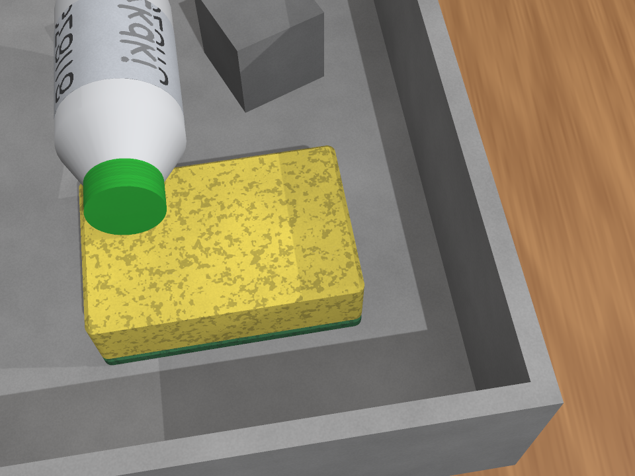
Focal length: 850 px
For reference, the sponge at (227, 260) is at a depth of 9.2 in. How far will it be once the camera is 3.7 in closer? 5.5 in.
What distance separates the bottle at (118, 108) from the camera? Approx. 8.9 in.
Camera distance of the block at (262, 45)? Approx. 10.5 in.
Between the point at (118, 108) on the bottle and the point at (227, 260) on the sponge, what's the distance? Approx. 2 in.
